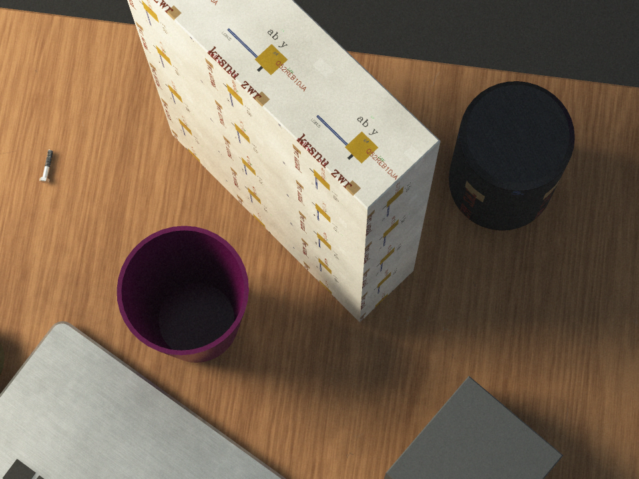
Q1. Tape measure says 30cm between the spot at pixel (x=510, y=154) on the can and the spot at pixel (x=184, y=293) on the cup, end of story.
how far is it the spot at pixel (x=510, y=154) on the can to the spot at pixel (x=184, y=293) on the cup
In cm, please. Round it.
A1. It comes to 30cm.

